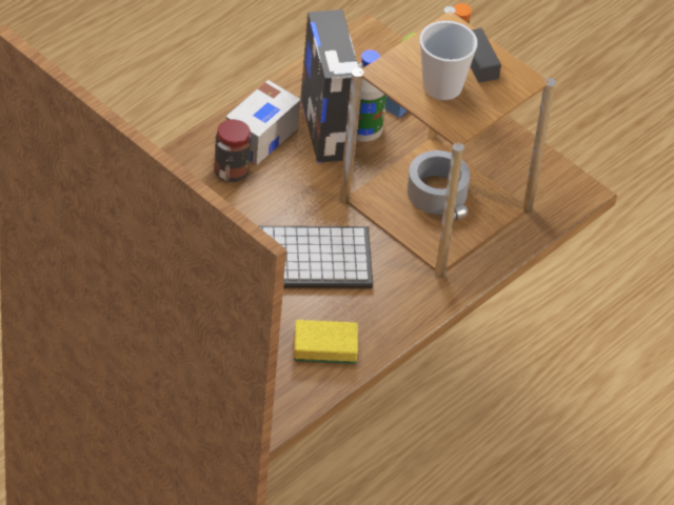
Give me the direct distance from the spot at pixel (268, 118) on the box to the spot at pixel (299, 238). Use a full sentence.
Measured in 3D, the distance from the spot at pixel (268, 118) on the box to the spot at pixel (299, 238) is 0.8 ft.
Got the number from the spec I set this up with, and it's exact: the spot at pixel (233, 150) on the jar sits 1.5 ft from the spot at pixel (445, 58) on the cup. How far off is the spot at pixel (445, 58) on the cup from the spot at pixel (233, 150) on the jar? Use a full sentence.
In the real scene, the spot at pixel (233, 150) on the jar and the spot at pixel (445, 58) on the cup are separated by 1.5 ft, point to point.
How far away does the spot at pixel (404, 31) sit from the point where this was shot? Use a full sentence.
The spot at pixel (404, 31) has a depth from the camera of 22.7 ft.
